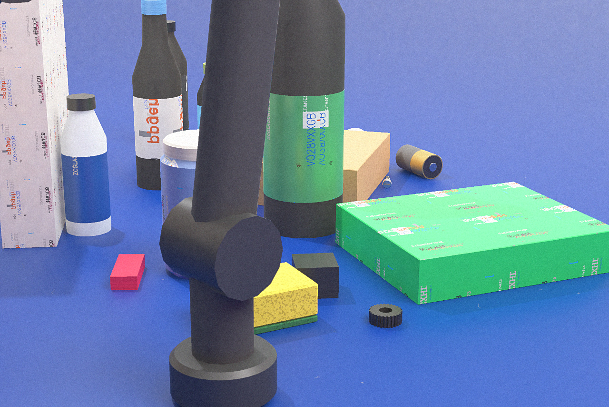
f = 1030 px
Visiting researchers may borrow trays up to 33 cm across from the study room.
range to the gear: 88.5 cm
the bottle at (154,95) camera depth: 124.3 cm
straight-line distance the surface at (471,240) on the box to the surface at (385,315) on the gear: 13.6 cm
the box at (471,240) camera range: 96.9 cm
